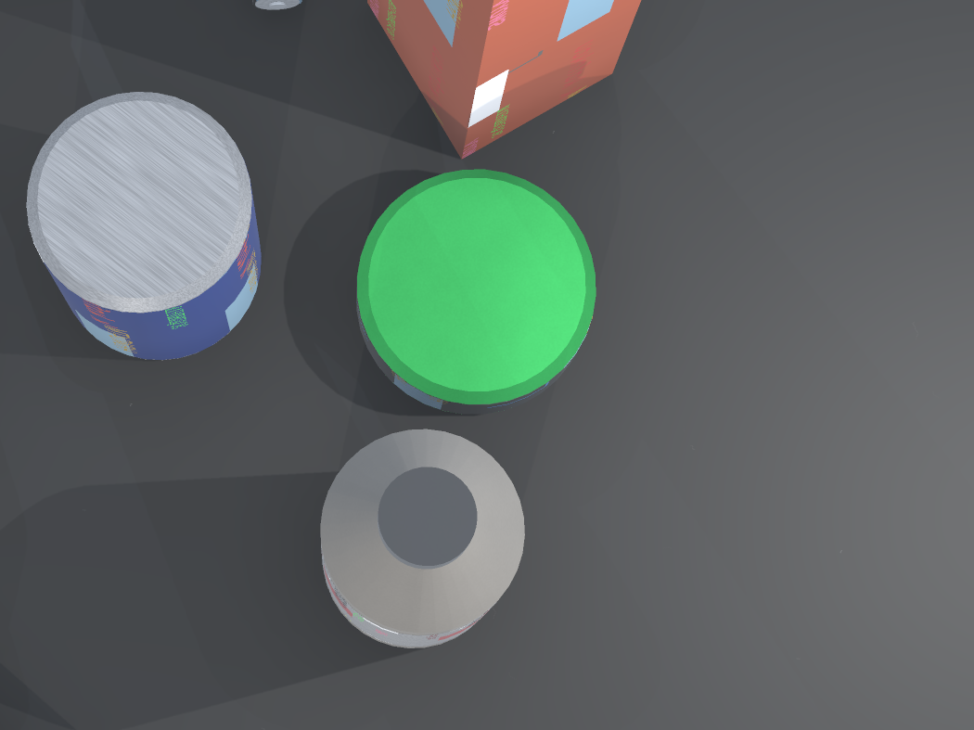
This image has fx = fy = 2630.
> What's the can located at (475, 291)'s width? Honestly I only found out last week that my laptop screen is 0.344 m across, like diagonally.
0.084 m.
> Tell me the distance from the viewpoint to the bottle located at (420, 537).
0.79 m.
